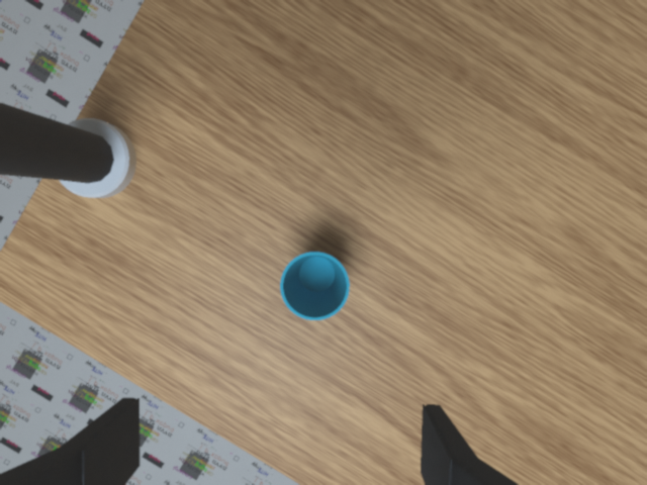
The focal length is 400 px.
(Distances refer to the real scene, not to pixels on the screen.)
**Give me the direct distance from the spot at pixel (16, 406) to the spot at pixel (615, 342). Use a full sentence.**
As the crow flies, the spot at pixel (16, 406) to the spot at pixel (615, 342) is 183.3 centimeters.

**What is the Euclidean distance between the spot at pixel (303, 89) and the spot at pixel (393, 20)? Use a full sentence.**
As the crow flies, the spot at pixel (303, 89) to the spot at pixel (393, 20) is 12.9 centimeters.

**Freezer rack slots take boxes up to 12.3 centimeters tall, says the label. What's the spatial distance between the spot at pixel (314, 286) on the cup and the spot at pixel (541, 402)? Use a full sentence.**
As the crow flies, the spot at pixel (314, 286) on the cup to the spot at pixel (541, 402) is 31.2 centimeters.

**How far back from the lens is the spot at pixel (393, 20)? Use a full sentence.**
The distance between the lens and the spot at pixel (393, 20) is 45.5 centimeters.

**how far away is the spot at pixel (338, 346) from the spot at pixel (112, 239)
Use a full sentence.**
The Euclidean distance from the spot at pixel (112, 239) to the spot at pixel (338, 346) measures 30.1 centimeters.

